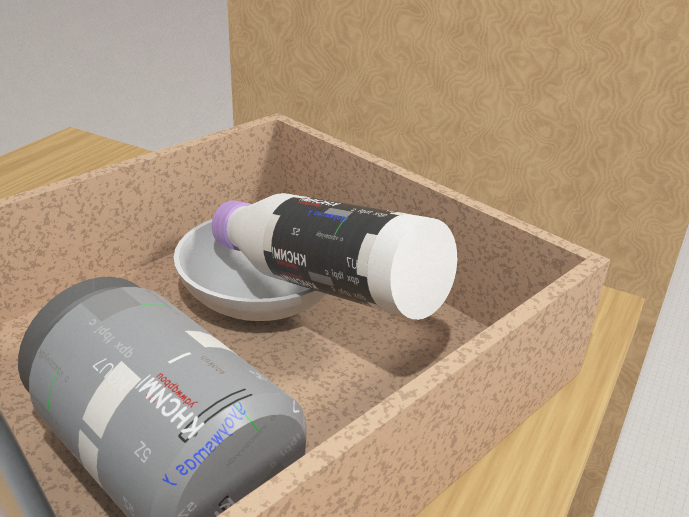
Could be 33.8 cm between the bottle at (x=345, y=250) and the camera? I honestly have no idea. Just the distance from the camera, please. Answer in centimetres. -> Approximately 35.8 centimetres.
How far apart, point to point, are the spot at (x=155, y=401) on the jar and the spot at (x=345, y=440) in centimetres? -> I get 7.3 centimetres.
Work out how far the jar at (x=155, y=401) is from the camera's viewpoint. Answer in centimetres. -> Its depth is about 27.7 centimetres.
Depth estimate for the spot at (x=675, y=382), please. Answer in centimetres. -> Estimated at 150 centimetres.
